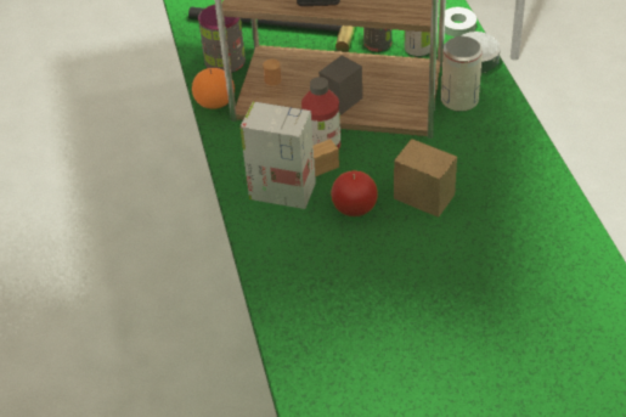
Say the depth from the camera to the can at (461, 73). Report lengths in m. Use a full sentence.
Seen from the camera, the can at (461, 73) lies at a depth of 1.84 meters.
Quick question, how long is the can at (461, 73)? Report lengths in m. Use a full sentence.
The span of the can at (461, 73) along its longest direction is 0.13 meters.
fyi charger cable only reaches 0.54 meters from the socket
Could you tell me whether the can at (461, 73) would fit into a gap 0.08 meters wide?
Yes.
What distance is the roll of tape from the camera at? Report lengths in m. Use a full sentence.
In camera coordinates, the roll of tape has a depth of 2.09 meters.
